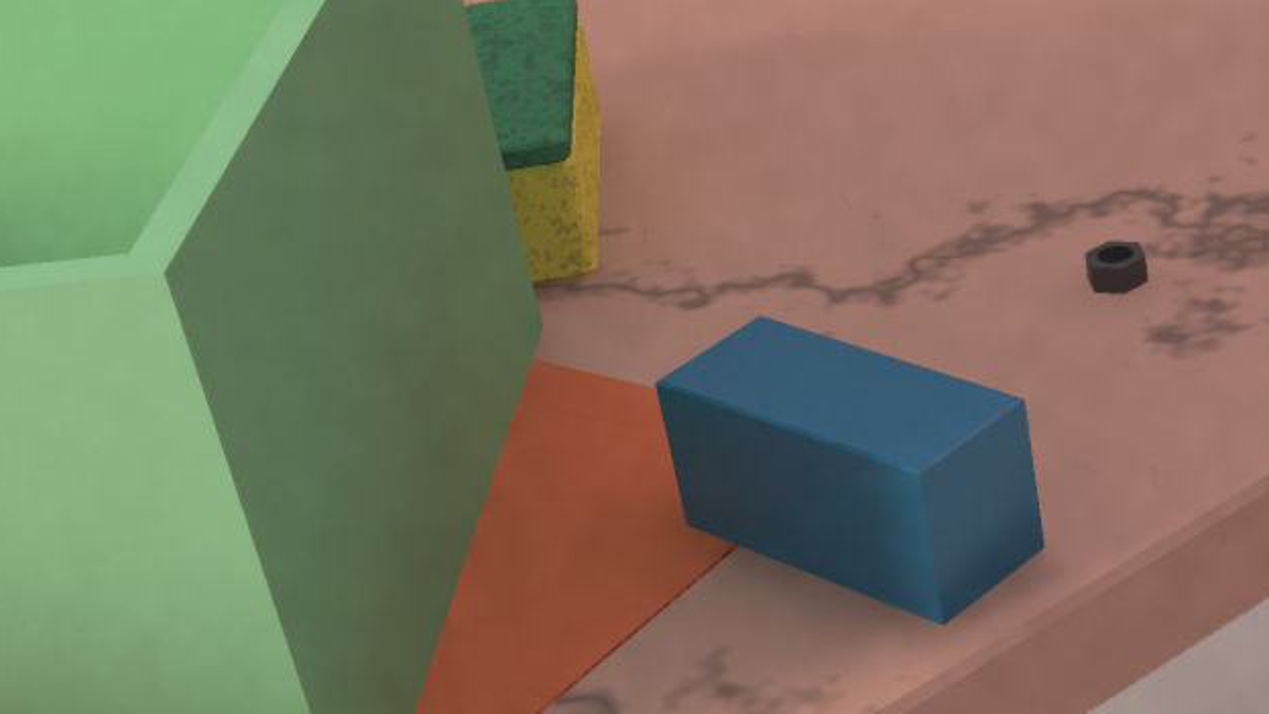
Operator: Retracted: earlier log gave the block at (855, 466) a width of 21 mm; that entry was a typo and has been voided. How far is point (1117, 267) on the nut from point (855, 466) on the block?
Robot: roughly 131 mm
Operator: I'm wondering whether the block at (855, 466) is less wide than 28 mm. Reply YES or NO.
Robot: NO
